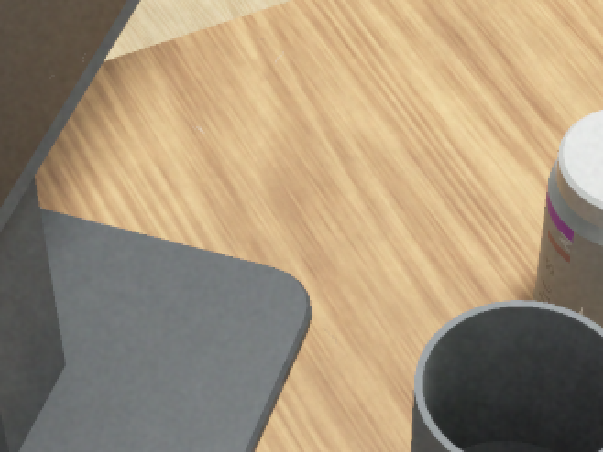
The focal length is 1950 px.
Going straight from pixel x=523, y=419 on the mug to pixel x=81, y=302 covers 20.4 centimetres.
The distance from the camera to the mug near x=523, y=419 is 81.1 centimetres.
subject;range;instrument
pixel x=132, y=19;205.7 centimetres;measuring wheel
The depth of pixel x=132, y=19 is 205.7 centimetres.
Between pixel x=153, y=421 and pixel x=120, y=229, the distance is 11.3 centimetres.
